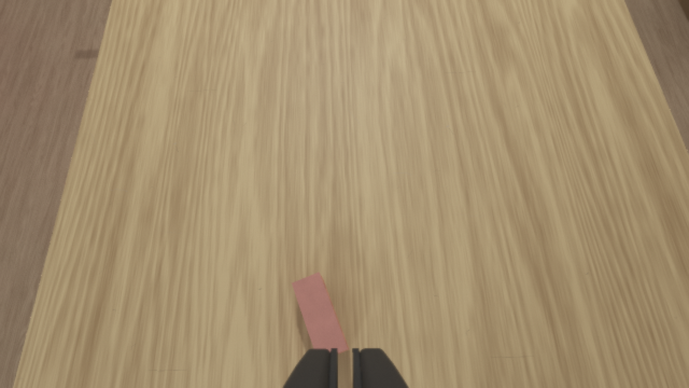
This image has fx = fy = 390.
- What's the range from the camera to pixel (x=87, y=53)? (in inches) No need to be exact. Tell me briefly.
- Approximately 65 inches.
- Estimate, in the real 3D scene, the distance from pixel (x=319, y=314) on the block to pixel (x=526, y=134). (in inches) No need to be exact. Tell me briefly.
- Estimated: 13 inches.
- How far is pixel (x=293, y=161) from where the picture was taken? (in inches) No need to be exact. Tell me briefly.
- I'd say 19 inches.
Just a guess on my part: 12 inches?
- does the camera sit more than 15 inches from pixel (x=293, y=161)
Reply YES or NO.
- YES
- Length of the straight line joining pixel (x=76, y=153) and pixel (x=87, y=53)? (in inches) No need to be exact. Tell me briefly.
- It comes to 57 inches.
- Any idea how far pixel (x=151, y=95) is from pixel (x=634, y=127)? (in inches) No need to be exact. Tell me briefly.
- I'd say 24 inches.
